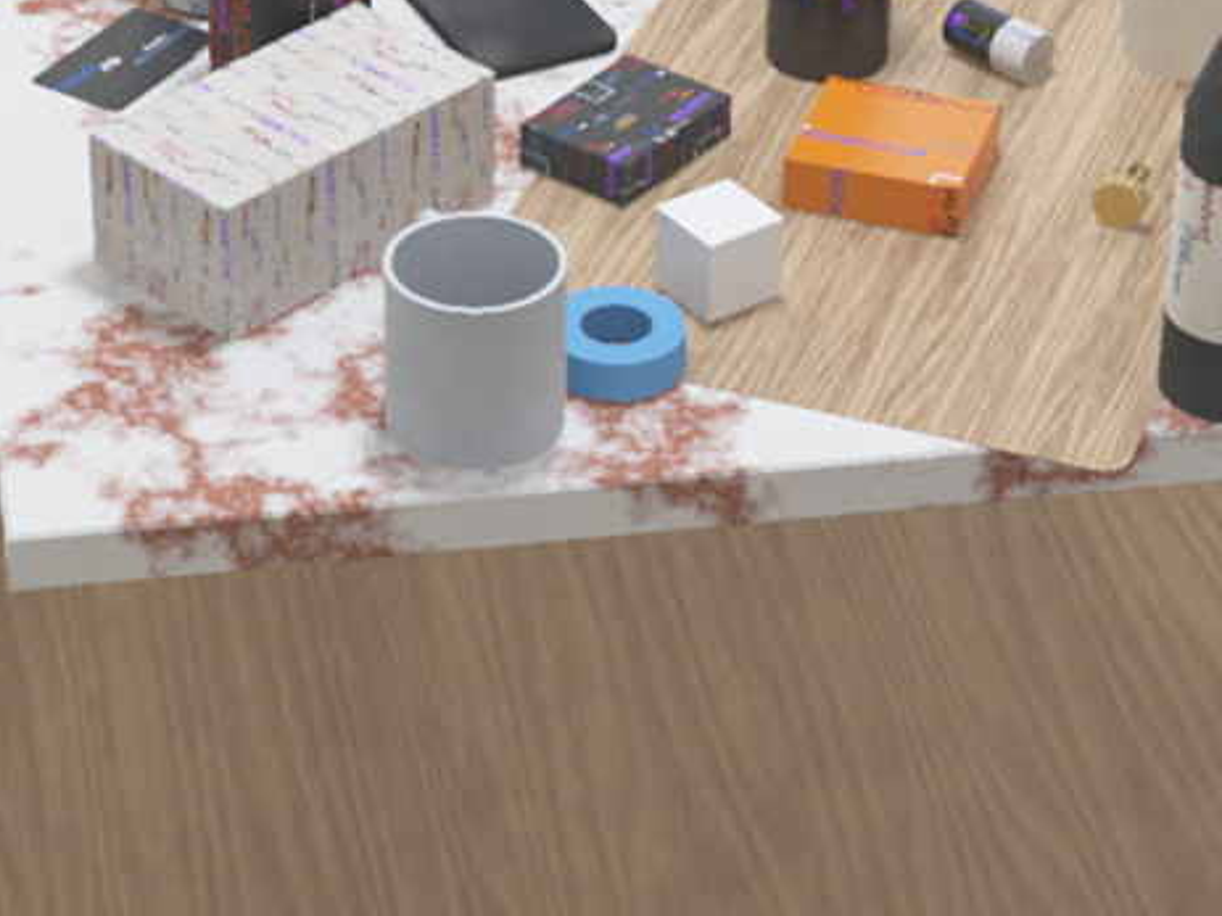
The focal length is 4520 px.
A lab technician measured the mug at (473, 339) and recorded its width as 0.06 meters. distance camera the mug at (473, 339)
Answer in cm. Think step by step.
Physical size = 6.0 cm (from the question)
Edge pixels: (386, 340), (566, 340)
Size in the image = 566 - 386 = 180 px
Distance = focal length * physical size / size in the image = 4520 * 6.0 / 180 = 150.7 cm
